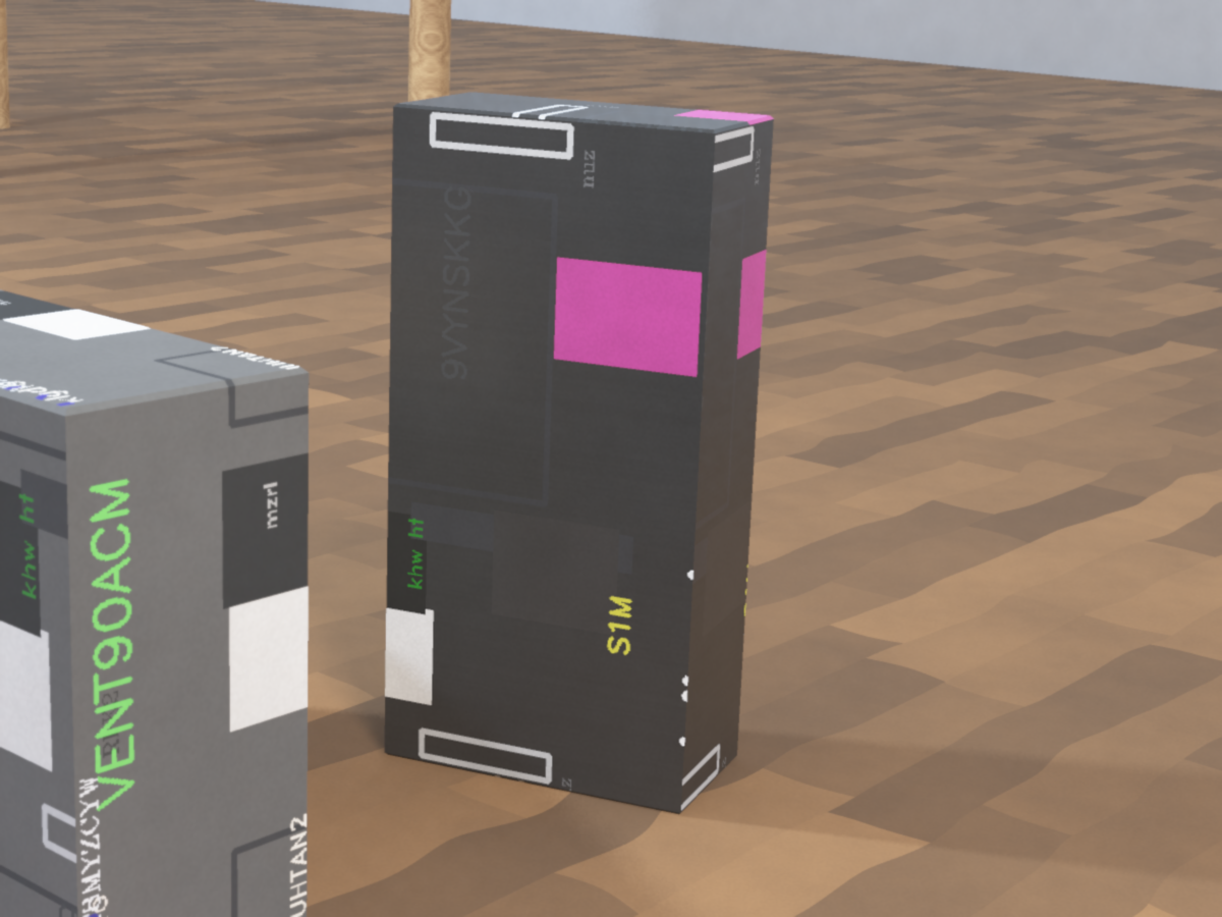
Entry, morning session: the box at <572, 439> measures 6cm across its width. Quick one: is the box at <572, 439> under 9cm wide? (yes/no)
Yes.
